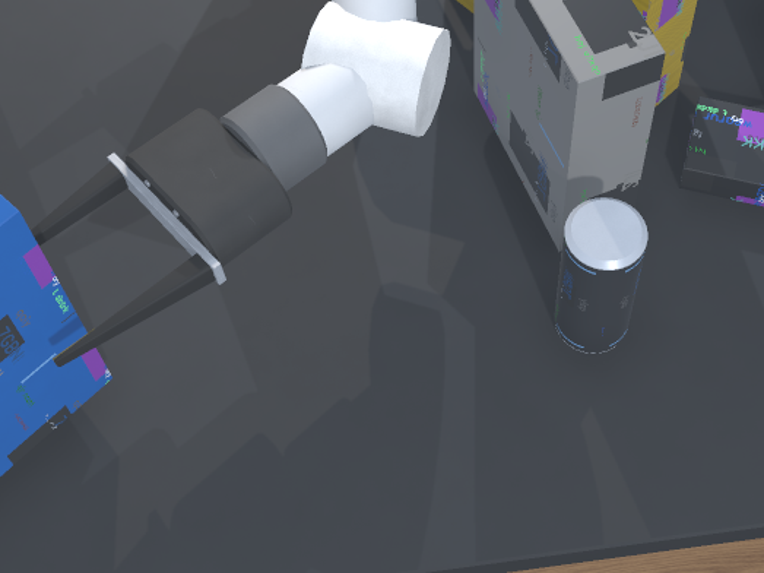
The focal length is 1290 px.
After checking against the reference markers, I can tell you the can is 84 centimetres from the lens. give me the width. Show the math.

Distance ≈ 84.0 cm (given)
Edge pixels: (559, 270), (637, 280)
Apparent size = √((637 − 559)² + (280 − 270)²) = 79 px
True size = distance × apparent size / focal length = 84.0 × 79 / 1290 = 5.1 cm
